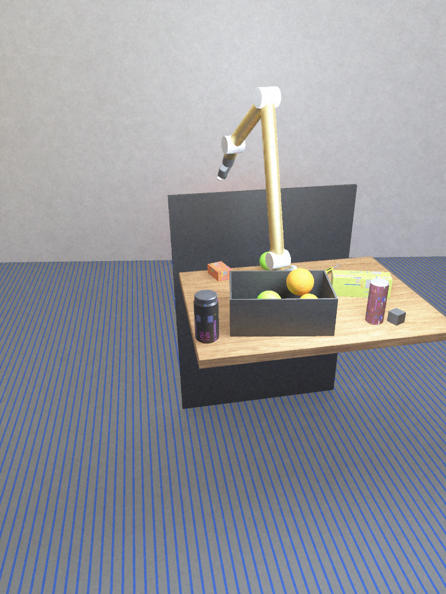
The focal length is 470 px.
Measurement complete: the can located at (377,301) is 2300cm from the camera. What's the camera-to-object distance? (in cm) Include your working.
2300cm can't be right, so I'll go by the picture.
True size ≈ 5.0 cm
Opposite edges: (368, 300), (385, 302)
Apparent size = √((385 - 368)² + (302 - 300)²) = 17 px
Distance = focal length × true size / apparent size = 470 × 5.0 / 17 = 138.2 cm
